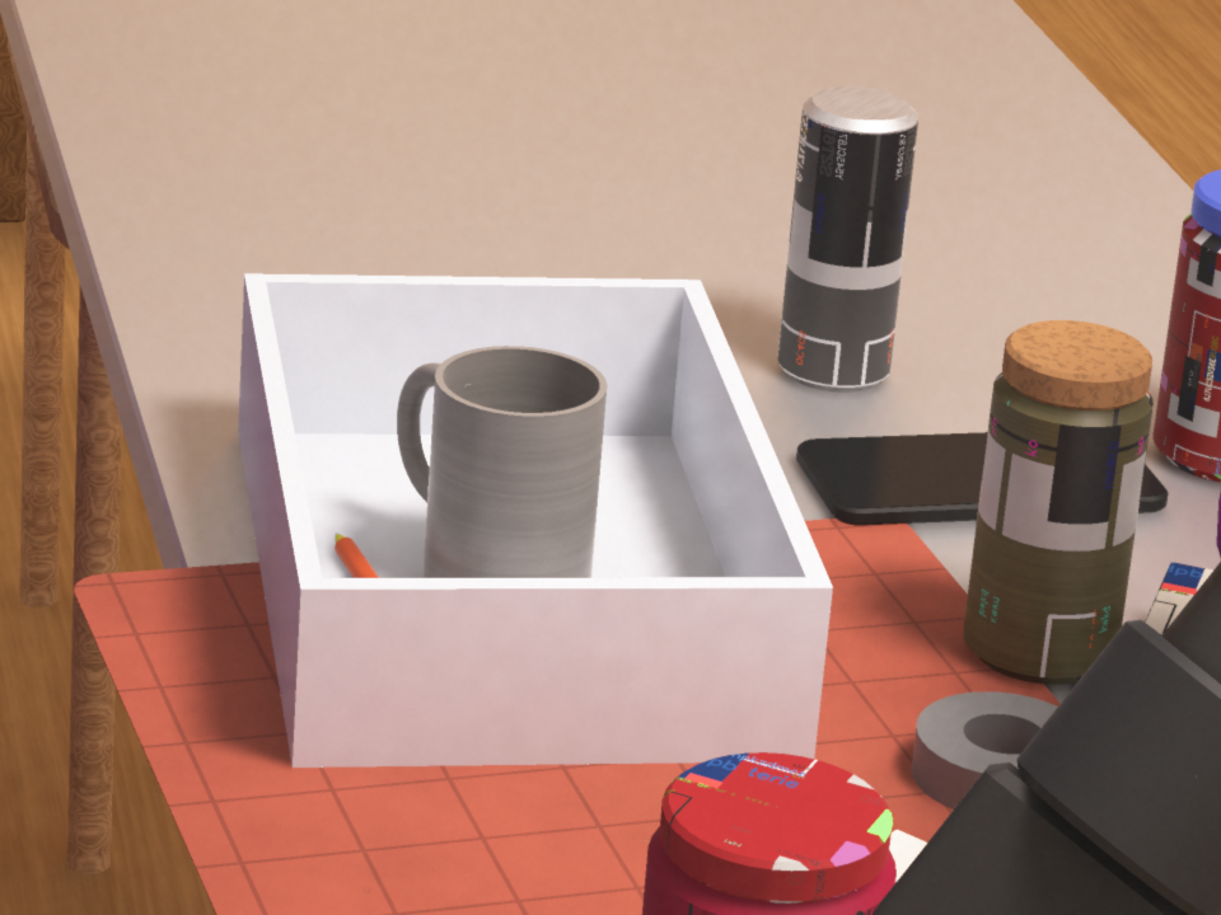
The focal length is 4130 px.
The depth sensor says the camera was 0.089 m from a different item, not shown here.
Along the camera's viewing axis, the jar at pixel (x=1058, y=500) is 1.6 m out.
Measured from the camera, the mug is 1.6 m away.
